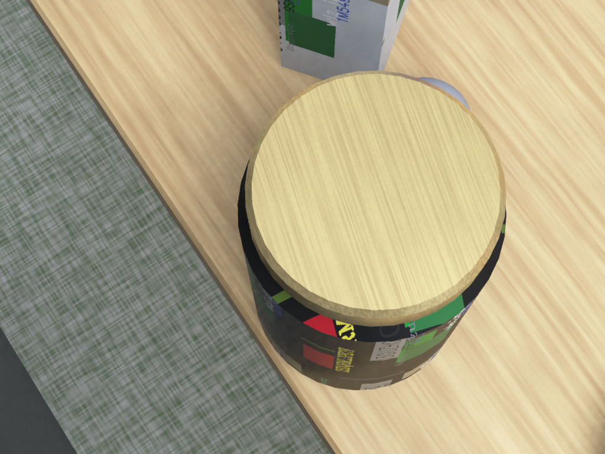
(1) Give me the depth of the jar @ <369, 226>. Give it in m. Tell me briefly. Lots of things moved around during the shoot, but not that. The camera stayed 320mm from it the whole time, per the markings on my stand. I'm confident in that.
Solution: 0.32 m.
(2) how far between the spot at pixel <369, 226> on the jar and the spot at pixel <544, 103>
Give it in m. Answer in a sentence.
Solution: It comes to 0.19 m.
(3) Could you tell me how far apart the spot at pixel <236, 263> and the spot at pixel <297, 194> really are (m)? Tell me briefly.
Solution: Straight line: 0.141 m.
